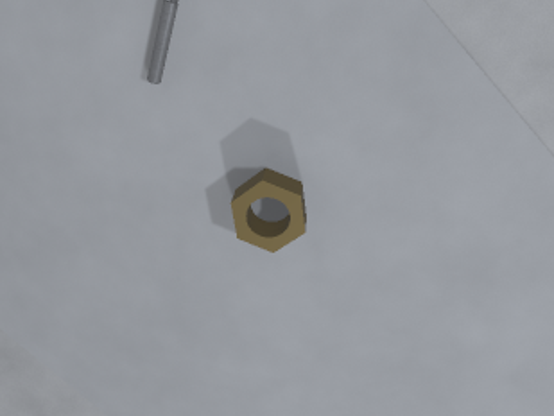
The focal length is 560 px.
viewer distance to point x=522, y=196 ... 32cm
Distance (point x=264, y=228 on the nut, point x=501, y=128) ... 13cm
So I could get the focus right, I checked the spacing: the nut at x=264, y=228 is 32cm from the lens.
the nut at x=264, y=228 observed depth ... 32cm
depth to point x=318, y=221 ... 33cm
